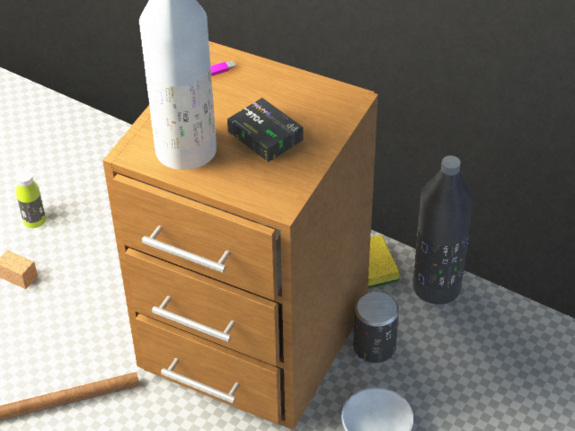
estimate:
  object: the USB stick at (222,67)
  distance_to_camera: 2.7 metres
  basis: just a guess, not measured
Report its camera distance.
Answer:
roughly 1.92 metres
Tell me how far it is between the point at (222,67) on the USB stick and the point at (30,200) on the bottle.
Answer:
roughly 0.59 metres
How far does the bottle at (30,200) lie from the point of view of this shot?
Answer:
roughly 2.32 metres
